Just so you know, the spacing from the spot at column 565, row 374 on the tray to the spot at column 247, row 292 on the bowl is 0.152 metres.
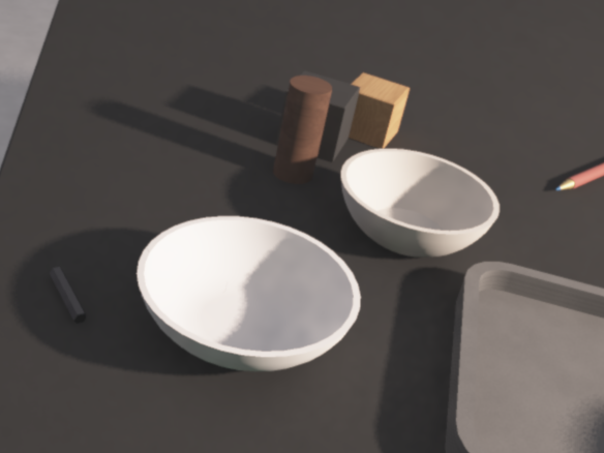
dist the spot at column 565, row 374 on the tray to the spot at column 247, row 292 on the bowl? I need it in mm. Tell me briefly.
According to the information above, 152 mm.
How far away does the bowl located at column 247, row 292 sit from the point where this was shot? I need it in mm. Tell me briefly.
398 mm from the camera.
